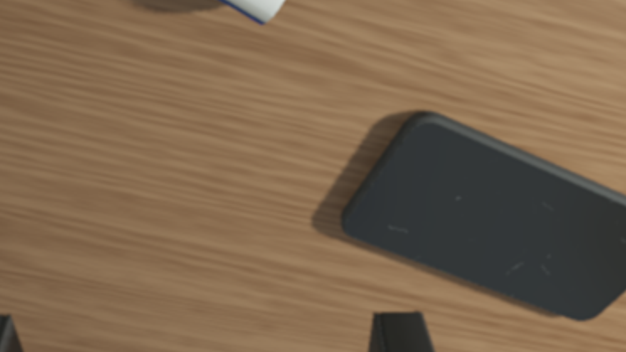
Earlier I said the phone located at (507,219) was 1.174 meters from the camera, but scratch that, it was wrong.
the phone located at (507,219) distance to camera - 0.347 meters
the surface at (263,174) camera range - 0.335 meters
